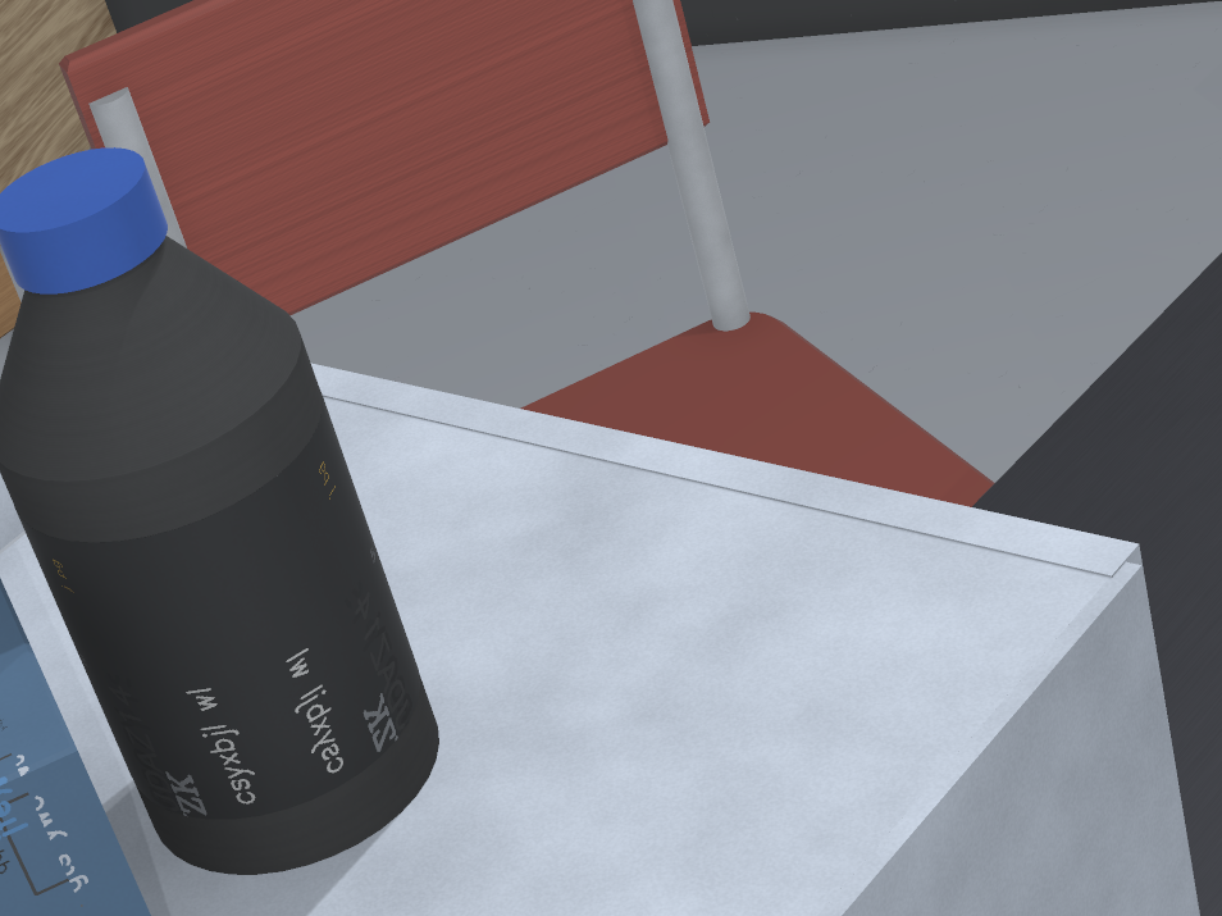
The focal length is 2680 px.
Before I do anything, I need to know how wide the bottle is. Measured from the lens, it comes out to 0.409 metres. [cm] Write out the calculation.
Distance = 40.9 cm (your figure)
Endpoints: (43, 571), (340, 446)
Apparent size = √((340 - 43)² + (571 - 446)²) = 322 px
Actual size = distance × apparent size / focal length = 40.9 × 322 / 2680 = 4.9 cm
